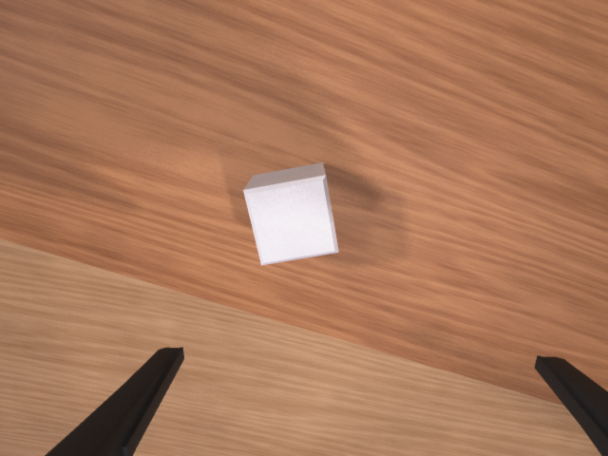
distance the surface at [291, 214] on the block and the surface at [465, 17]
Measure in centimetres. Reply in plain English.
10 centimetres
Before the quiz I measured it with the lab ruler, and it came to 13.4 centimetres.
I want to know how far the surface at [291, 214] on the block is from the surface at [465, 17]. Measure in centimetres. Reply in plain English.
I get 13.4 centimetres.
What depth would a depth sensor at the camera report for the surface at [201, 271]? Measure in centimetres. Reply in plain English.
The camera is 24 centimetres from the surface at [201, 271].
